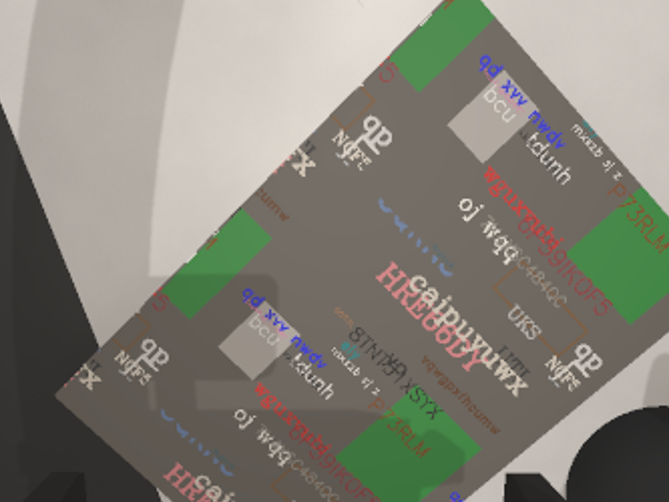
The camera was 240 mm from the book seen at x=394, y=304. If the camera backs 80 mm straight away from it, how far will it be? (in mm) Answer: 320 mm
